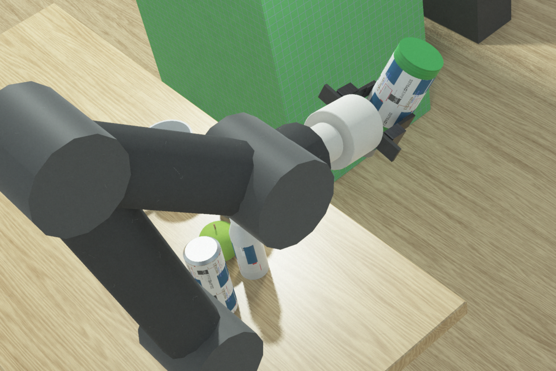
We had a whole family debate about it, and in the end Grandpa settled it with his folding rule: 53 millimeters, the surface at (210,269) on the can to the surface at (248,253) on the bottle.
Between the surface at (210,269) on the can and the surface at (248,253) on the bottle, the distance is 53 millimeters.
